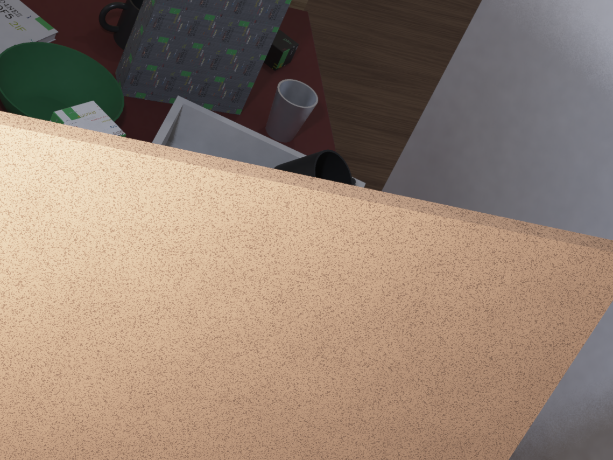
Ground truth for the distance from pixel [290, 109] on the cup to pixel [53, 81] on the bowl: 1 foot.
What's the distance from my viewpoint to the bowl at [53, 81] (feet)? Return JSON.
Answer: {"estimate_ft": 8.1}
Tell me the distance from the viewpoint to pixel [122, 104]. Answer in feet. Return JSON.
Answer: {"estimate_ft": 7.9}
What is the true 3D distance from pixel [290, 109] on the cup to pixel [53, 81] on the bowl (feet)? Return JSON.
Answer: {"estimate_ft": 1}
